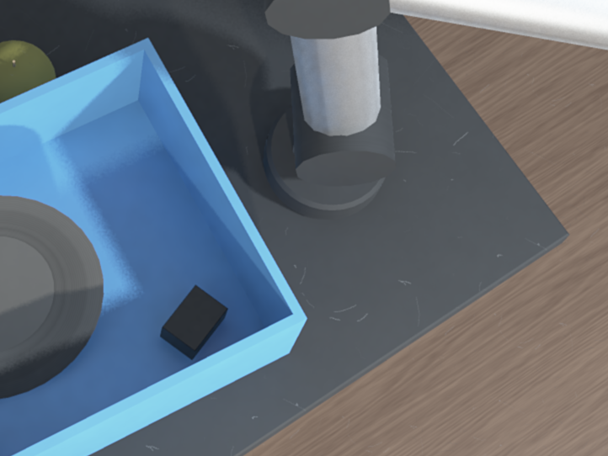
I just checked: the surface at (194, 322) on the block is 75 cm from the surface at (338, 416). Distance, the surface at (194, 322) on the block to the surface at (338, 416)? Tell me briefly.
You said it's 75 cm.

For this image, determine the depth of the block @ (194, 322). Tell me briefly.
119 cm from the camera.

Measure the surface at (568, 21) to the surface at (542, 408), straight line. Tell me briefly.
It comes to 105 cm.

